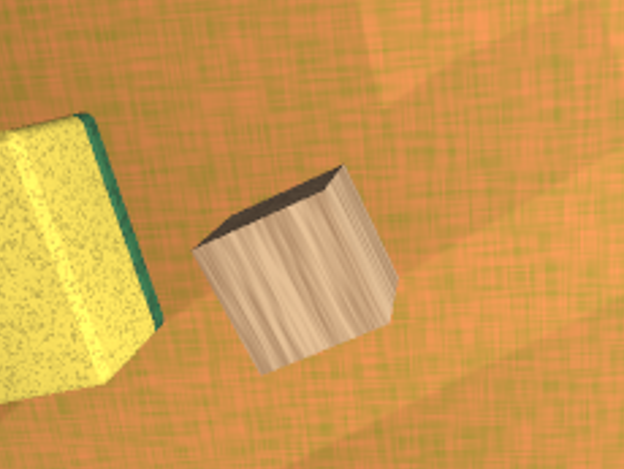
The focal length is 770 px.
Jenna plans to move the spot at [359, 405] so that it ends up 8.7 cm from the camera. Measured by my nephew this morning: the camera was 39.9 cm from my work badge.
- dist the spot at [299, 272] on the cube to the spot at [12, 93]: 9.2 cm.
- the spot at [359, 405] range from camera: 21.3 cm.
